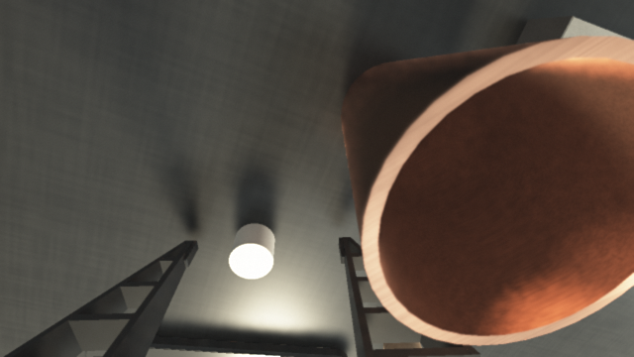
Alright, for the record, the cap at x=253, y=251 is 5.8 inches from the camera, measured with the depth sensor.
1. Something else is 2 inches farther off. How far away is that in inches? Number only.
7.8
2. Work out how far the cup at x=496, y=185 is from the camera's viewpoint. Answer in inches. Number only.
4
